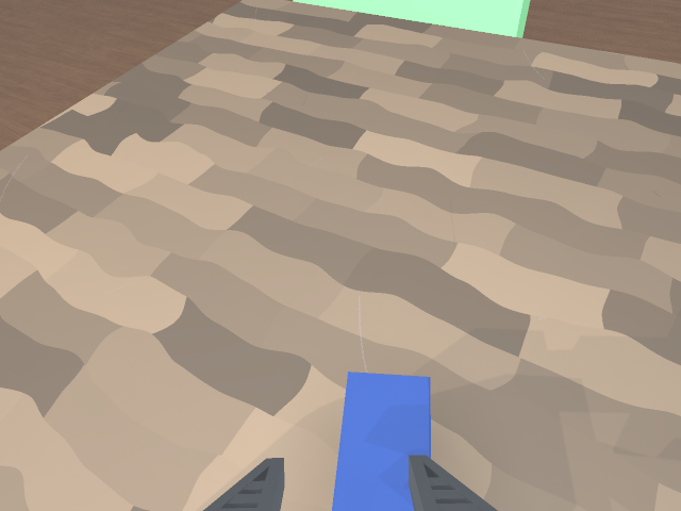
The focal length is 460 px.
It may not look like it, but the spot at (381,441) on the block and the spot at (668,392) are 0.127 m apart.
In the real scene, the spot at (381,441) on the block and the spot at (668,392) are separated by 0.127 m, point to point.
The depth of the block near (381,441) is 0.143 m.
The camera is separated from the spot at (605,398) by 0.184 m.
